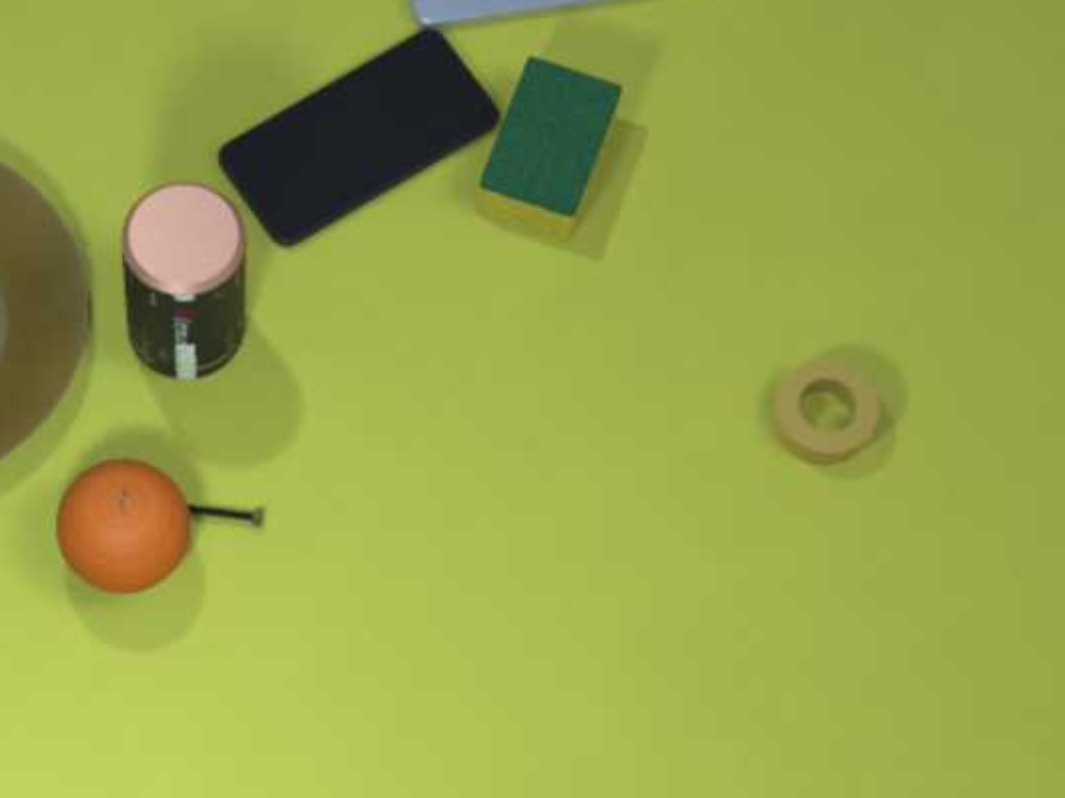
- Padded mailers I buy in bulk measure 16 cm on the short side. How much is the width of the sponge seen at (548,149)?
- 6 cm.
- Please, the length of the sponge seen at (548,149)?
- 9 cm.
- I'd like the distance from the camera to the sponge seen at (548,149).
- 193 cm.
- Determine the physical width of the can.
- 6 cm.
